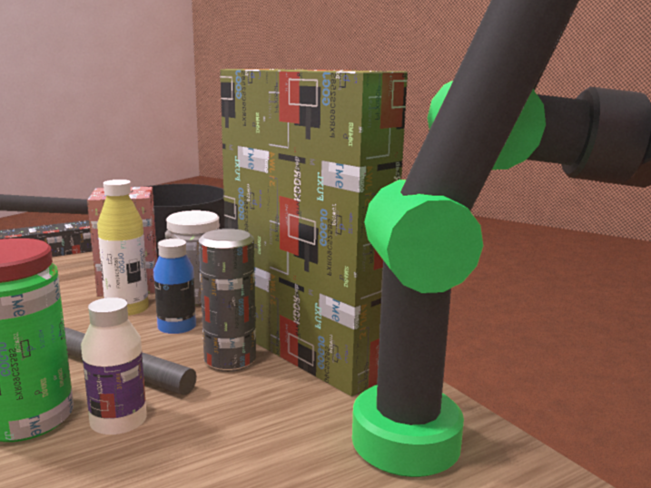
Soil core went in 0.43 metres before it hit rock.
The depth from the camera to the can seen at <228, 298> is 0.564 metres.
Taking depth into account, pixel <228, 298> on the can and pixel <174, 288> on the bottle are 0.116 metres apart.
